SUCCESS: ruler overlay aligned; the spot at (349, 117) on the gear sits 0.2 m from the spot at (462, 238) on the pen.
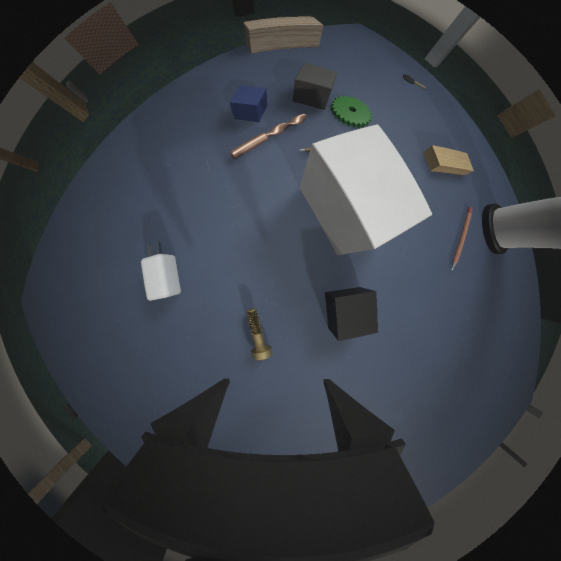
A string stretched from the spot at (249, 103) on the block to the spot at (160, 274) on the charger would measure 0.184 m.
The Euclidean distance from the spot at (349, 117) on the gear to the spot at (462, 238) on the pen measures 0.2 m.
